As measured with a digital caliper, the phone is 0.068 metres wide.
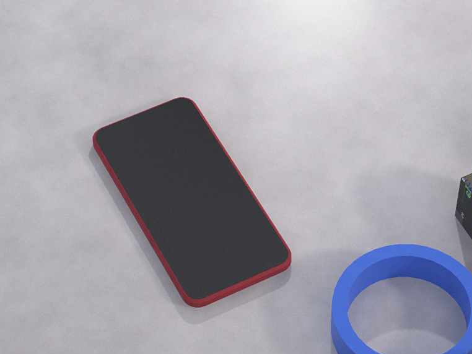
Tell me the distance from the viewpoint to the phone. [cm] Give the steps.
Actual size = 6.8 cm (given)
Edges: (142, 228), (239, 172)
Apparent size = √((239 − 142)² + (228 − 172)²) = 112 px
Focal length ≈ 1590 px
Distance = focal length × actual size ÷ apparent size = 1590 × 6.8 ÷ 112 = 96.5 cm
